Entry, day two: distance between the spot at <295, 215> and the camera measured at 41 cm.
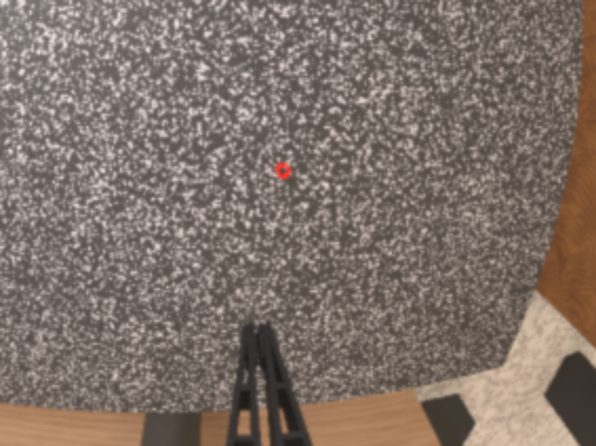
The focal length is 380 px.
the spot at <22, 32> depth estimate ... 27.3 cm.
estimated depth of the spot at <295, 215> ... 41 cm.
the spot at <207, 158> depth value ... 36.7 cm.
